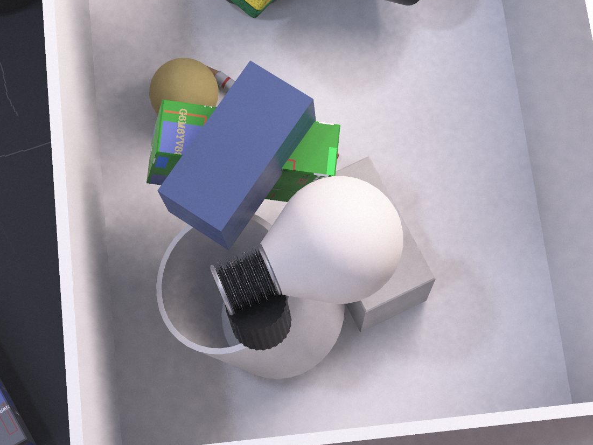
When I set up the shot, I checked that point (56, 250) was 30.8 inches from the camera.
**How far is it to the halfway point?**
15.4 inches

